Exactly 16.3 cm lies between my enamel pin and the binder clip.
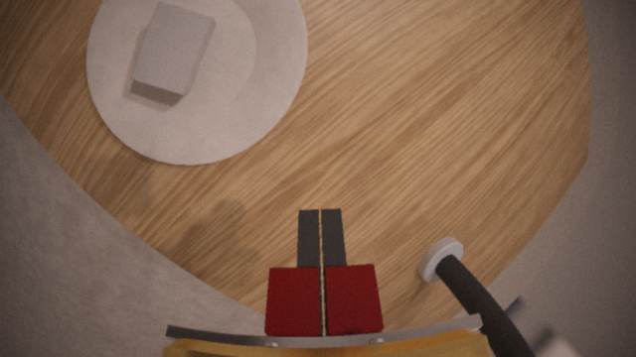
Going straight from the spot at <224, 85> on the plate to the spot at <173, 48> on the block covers 6.3 cm.
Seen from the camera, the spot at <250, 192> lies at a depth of 26.3 cm.
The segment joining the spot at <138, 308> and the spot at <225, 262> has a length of 124.5 cm.
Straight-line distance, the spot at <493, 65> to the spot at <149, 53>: 39.5 cm.
